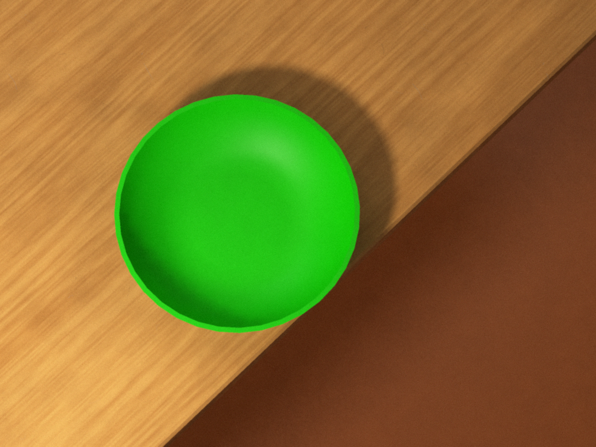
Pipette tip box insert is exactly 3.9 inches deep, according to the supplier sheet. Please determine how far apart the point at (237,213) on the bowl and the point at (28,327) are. 5.7 inches
